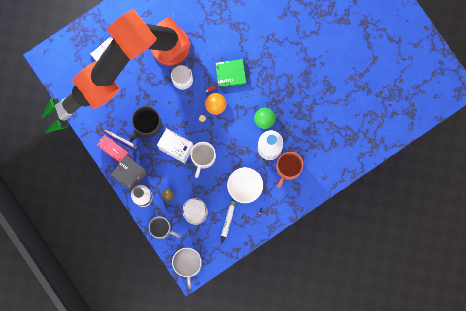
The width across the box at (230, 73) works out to 9 cm.
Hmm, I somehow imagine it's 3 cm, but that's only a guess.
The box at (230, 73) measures 9 cm across.
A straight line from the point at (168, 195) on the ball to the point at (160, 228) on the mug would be 11 cm long.
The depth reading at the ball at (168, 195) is 500 cm.
